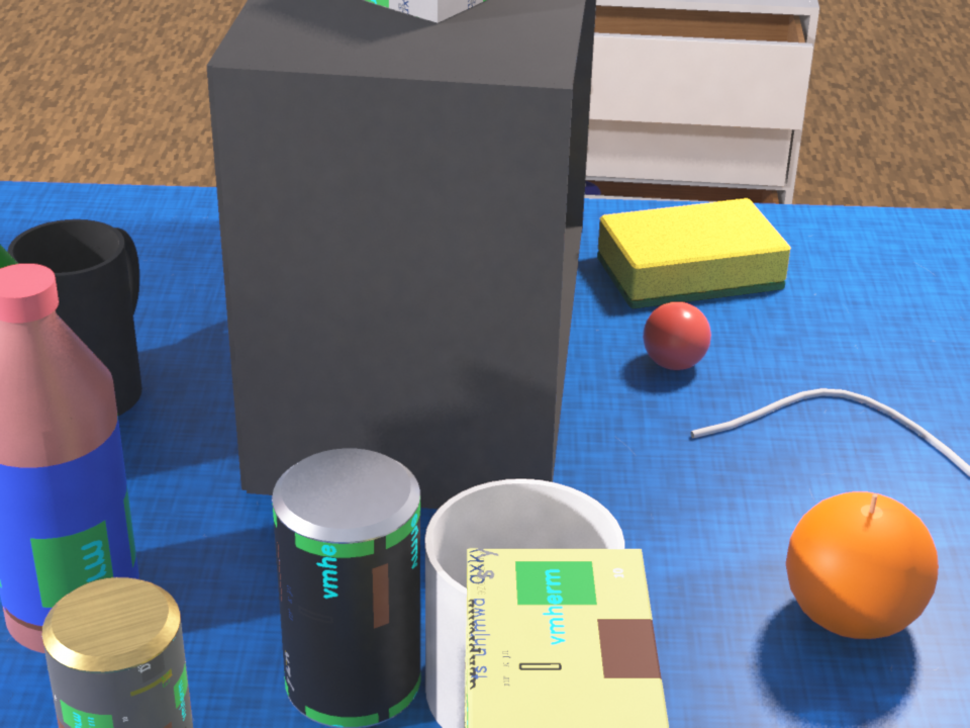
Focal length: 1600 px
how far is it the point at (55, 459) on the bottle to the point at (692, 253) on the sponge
49.4 centimeters
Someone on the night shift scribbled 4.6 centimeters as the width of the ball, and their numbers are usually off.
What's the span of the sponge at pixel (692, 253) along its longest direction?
12.7 centimeters
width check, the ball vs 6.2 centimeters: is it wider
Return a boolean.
False
